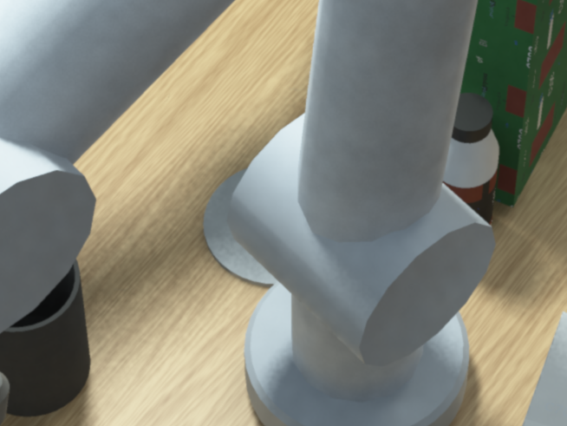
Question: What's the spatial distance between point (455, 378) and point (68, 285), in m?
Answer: 0.25

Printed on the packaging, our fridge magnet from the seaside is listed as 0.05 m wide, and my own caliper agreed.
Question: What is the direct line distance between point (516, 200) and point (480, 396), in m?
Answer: 0.15

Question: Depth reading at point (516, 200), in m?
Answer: 1.81

